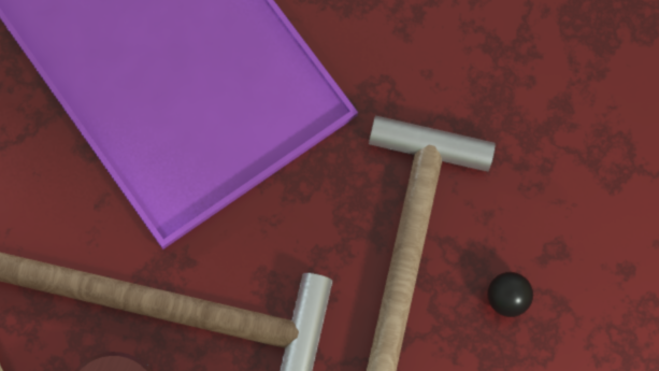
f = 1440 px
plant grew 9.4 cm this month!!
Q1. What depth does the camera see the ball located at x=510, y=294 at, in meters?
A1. About 1.25 meters

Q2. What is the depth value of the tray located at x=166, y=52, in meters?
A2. About 1.33 meters

